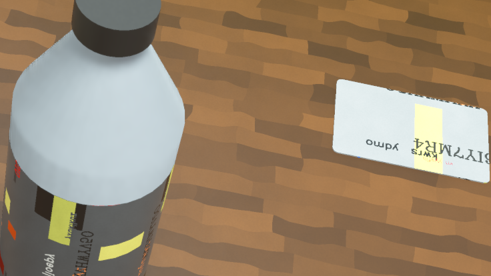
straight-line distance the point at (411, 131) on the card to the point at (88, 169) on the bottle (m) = 0.273
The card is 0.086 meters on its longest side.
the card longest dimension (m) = 0.086
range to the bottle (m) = 0.445
